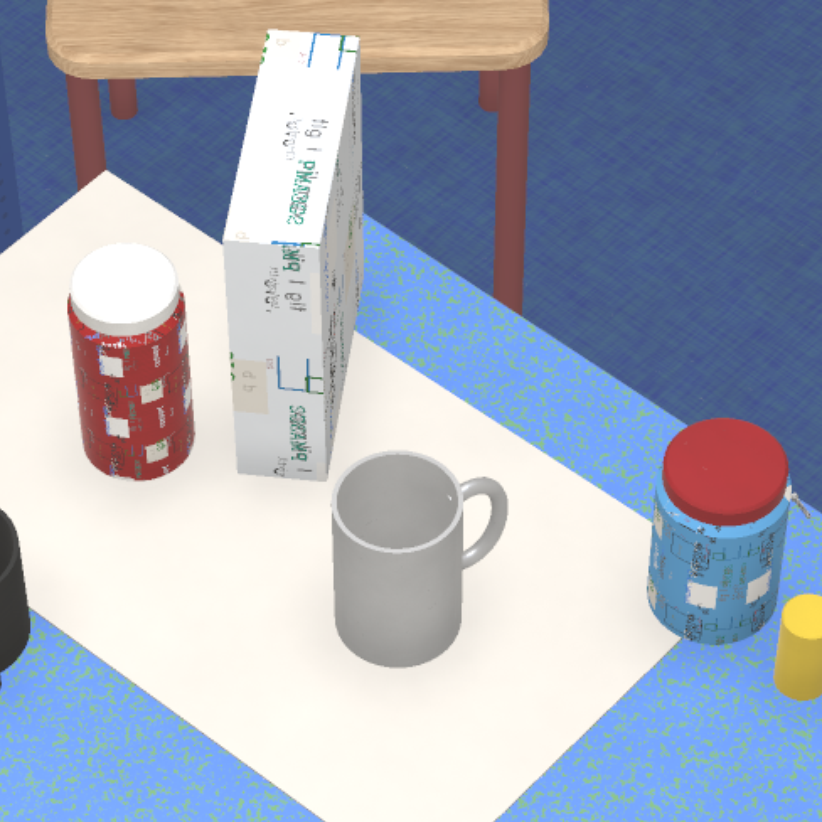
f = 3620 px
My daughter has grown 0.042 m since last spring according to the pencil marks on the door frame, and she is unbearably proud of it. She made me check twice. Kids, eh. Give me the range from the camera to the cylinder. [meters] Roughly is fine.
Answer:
about 2.1 m
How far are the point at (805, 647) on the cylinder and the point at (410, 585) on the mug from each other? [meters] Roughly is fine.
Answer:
about 0.2 m
